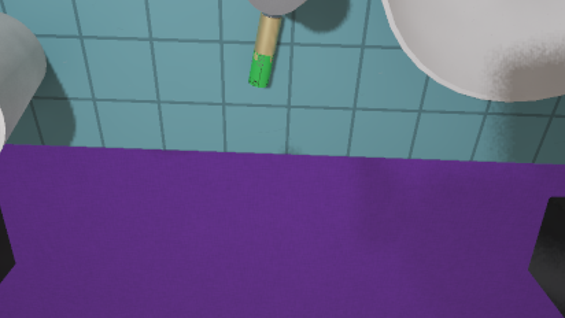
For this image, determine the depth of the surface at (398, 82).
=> 32.3 cm.
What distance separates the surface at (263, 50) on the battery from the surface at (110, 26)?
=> 10.6 cm.
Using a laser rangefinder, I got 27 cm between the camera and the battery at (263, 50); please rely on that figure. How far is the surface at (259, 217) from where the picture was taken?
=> 131.4 cm.
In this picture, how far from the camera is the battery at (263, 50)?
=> 27 cm.
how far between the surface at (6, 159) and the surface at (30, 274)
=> 46.1 cm.
